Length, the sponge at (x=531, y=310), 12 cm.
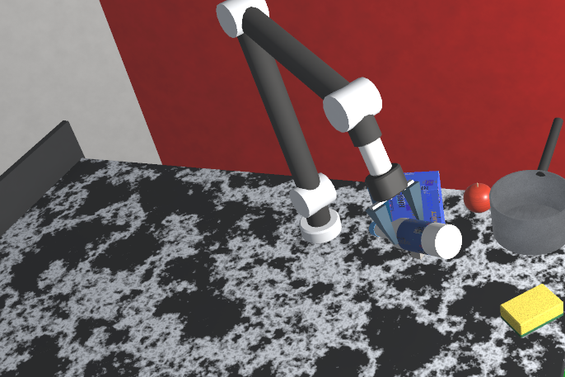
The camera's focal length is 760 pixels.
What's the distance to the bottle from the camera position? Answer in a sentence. The depth of the bottle is 153 cm.
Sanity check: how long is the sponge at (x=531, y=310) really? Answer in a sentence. Along its longest axis, the sponge at (x=531, y=310) measures 12 cm.
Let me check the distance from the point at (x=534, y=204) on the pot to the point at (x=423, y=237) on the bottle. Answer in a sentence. Going straight from the point at (x=534, y=204) on the pot to the point at (x=423, y=237) on the bottle covers 51 cm.
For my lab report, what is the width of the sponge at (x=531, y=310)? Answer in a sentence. The true width of the sponge at (x=531, y=310) is 8 cm.
